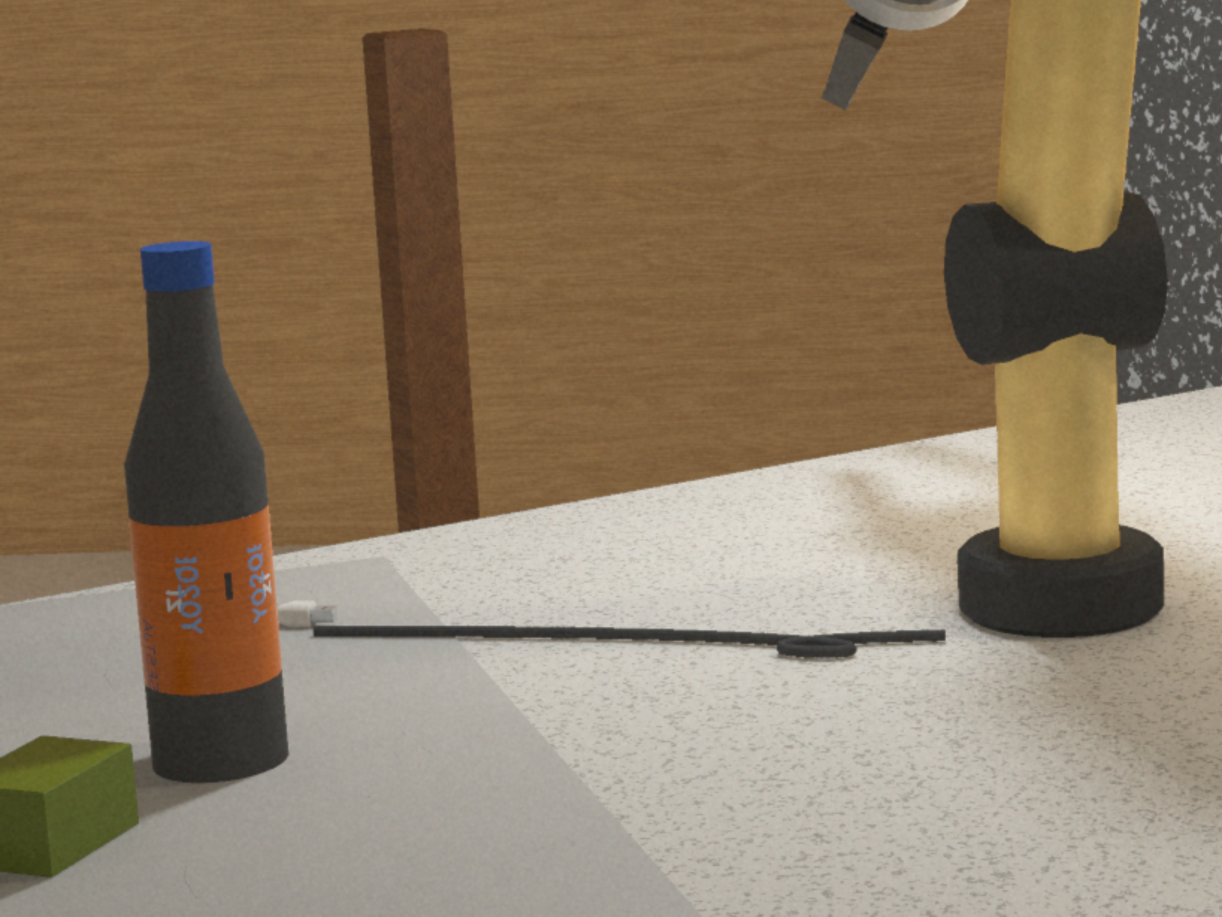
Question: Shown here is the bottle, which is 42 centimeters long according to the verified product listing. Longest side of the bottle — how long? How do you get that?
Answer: Physical size ≈ 42.0 cm (as stated)
So the length is 42.0 cm.
